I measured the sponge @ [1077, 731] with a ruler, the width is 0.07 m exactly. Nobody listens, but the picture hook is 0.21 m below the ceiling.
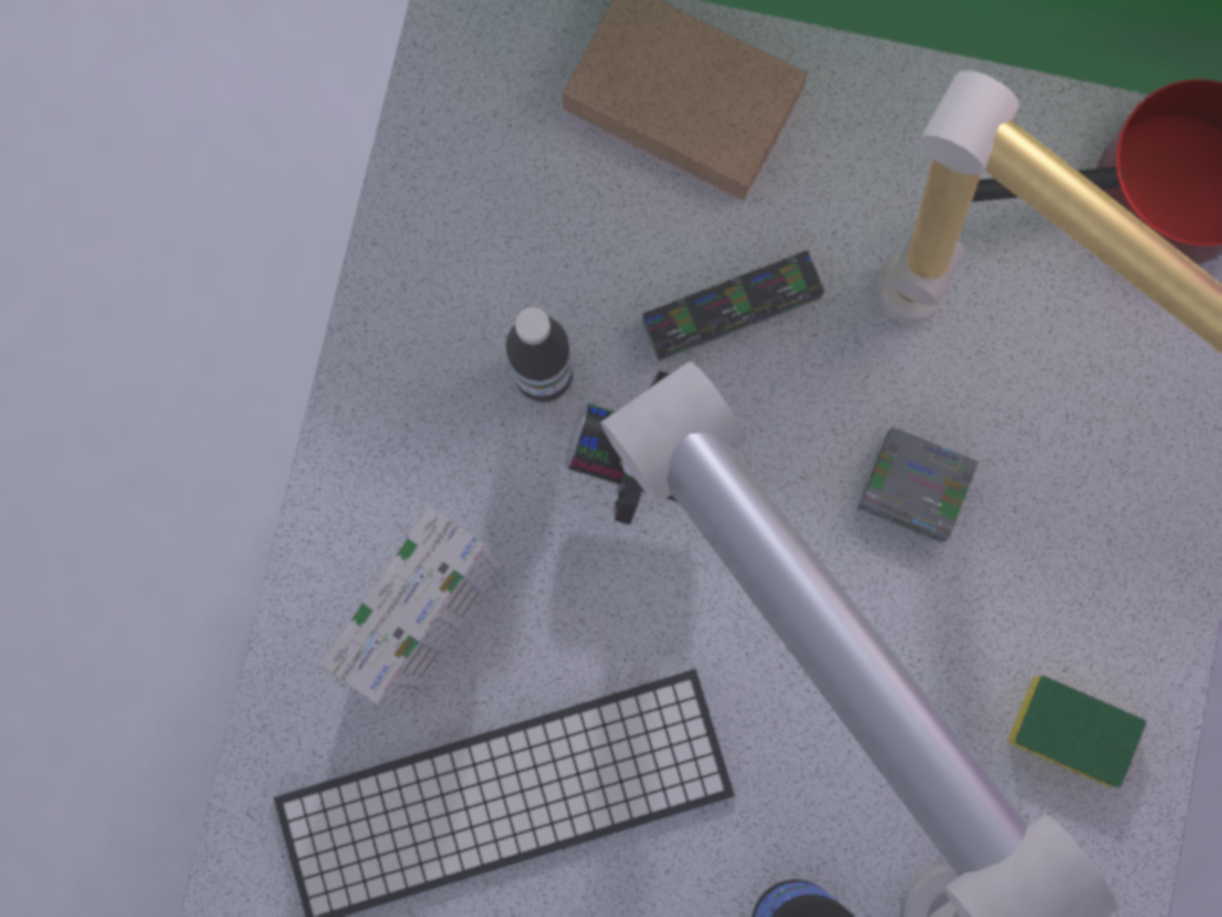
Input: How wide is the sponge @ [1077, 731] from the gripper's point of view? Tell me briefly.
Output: The sponge @ [1077, 731] has a width of 0.07 m.
